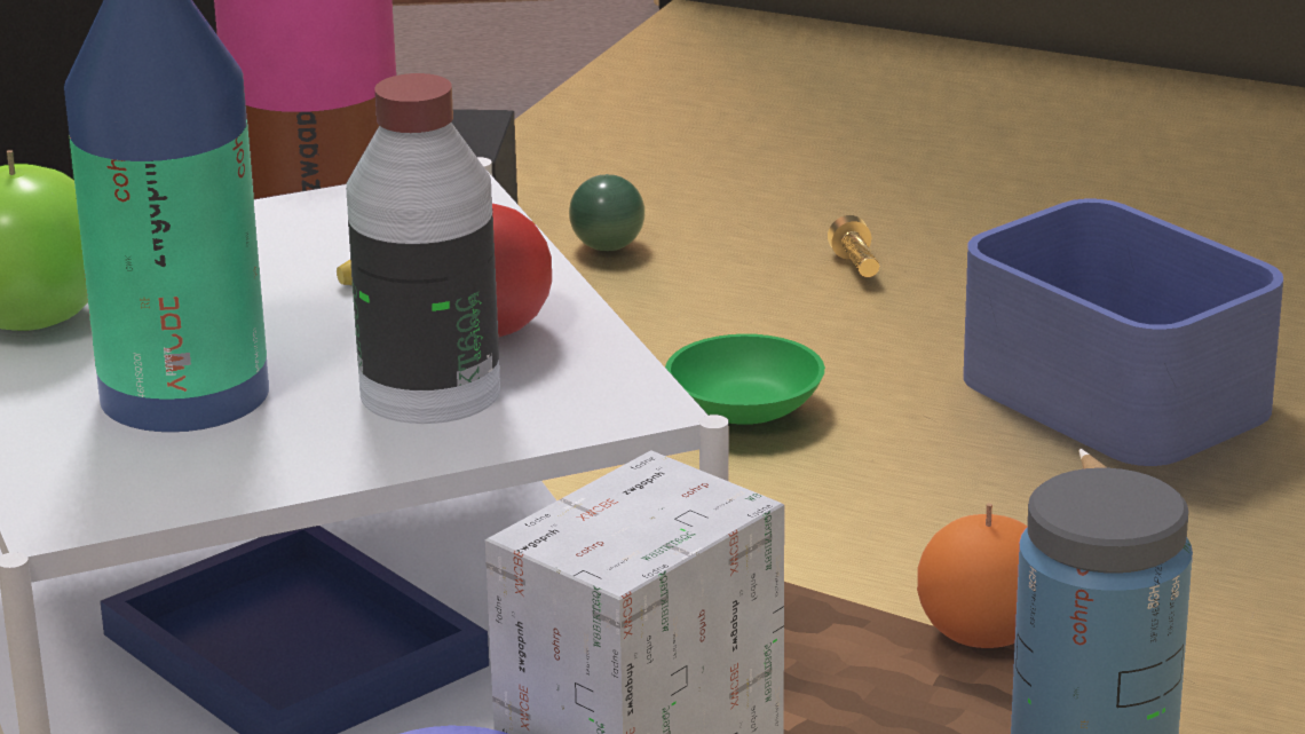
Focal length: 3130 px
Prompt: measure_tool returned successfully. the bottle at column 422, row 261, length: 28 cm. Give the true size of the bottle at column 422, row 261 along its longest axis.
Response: 28 cm.

